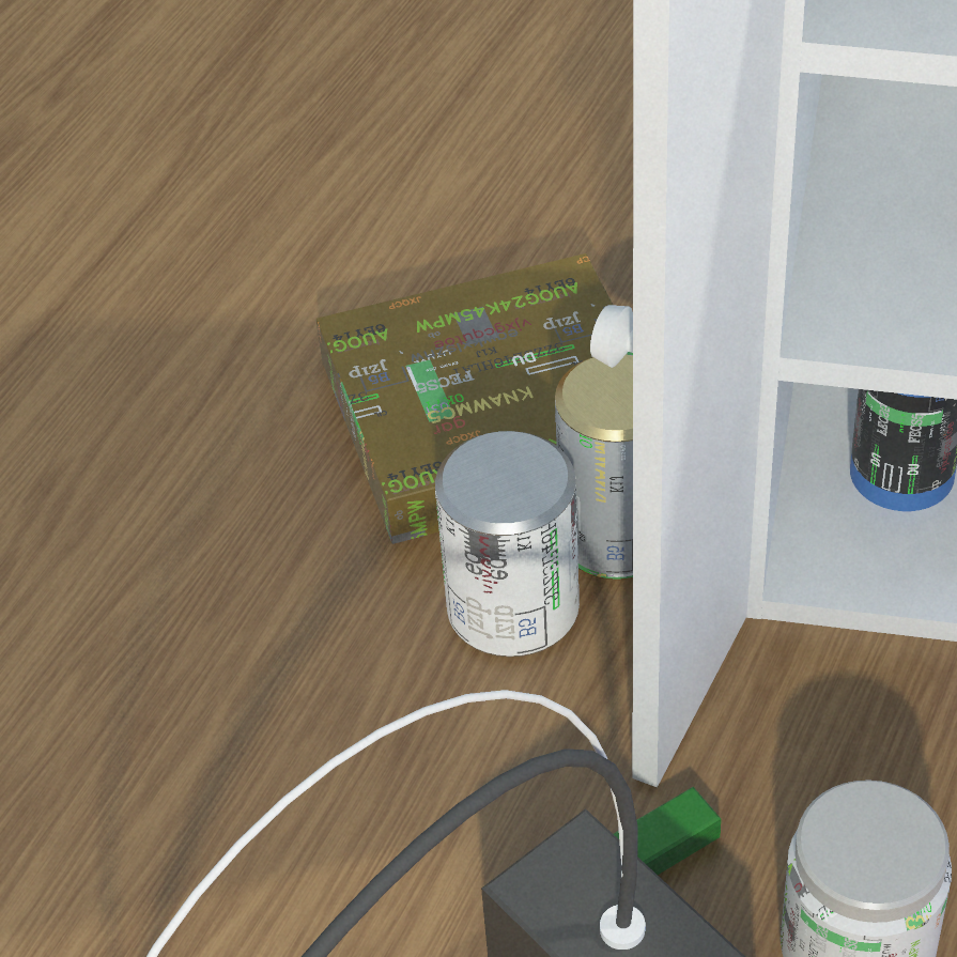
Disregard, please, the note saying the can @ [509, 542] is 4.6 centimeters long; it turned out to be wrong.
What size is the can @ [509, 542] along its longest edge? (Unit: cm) 12.5
